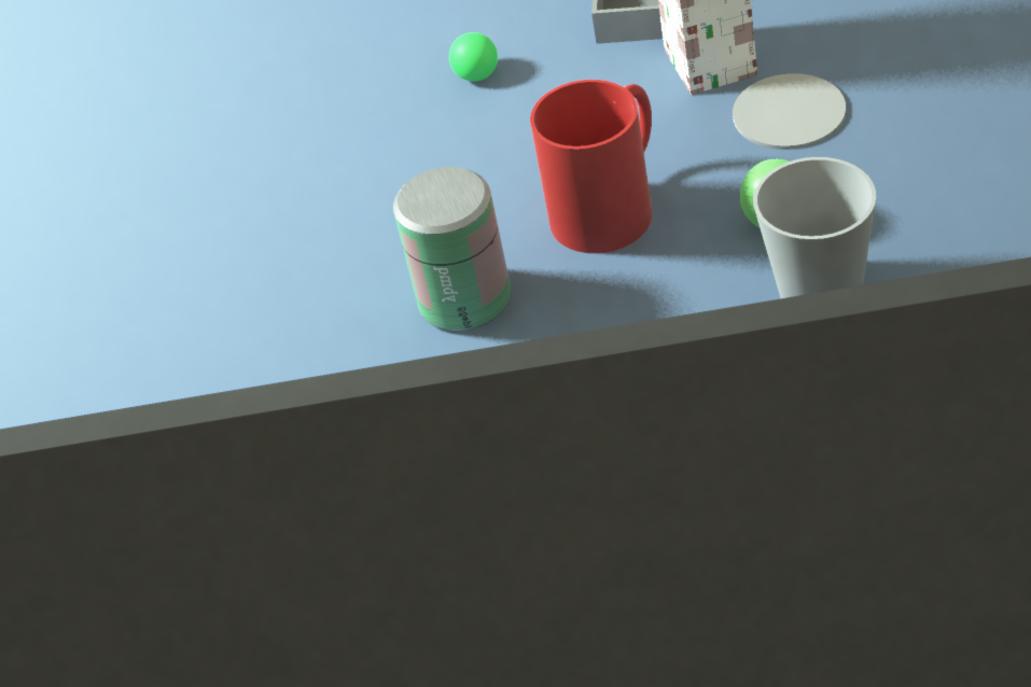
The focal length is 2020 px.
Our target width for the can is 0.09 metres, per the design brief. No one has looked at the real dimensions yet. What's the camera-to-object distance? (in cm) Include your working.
Physical size: about 7.2 cm
Endpoints: (407, 260), (500, 236)
Size in the image = sqrt((500 - 407)^2 + (260 - 236)^2) = 96 px
Distance from the camera = focal length * physical size / size in the image = 2020 * 7.2 / 96 = 151.5 cm
